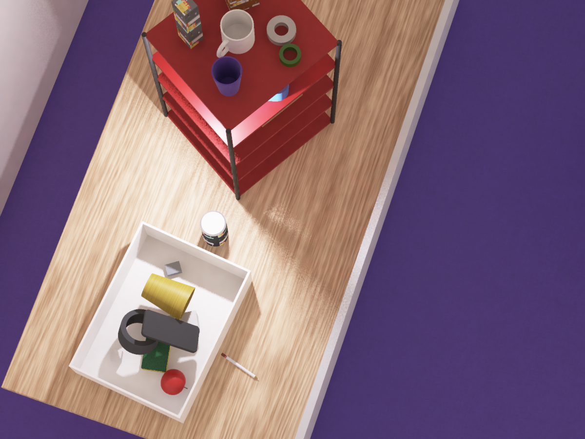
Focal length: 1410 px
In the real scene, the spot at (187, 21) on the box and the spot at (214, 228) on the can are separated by 2.2 ft, point to point.
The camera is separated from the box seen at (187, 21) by 9.9 ft.
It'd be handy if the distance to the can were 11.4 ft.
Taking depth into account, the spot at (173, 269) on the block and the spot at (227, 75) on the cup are 2.2 ft apart.
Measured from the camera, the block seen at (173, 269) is 11.8 ft away.
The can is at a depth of 11.5 ft.
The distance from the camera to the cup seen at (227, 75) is 10.3 ft.
